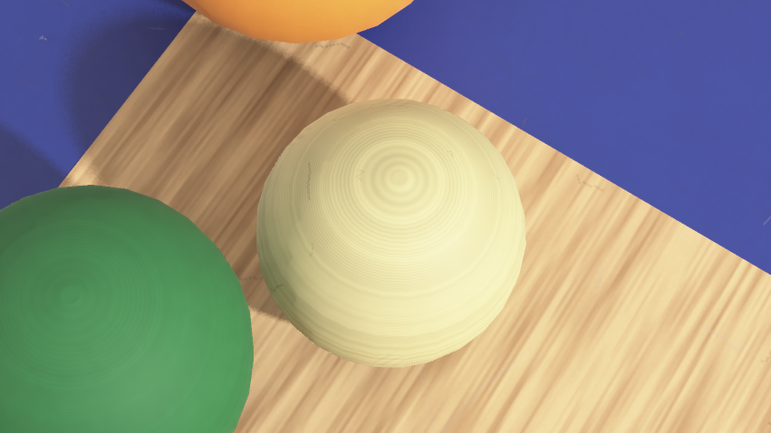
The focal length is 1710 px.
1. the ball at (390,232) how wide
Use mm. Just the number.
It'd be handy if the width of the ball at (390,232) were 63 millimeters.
55
